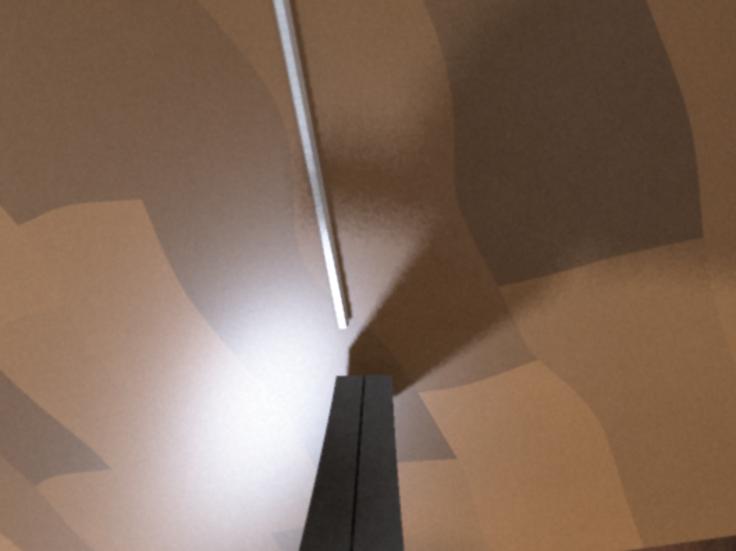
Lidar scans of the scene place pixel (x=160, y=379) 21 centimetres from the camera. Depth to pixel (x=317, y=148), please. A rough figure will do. 15 centimetres.
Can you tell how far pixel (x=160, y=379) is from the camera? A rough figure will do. Depth: 21 centimetres.
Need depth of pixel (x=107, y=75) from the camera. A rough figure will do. 15 centimetres.
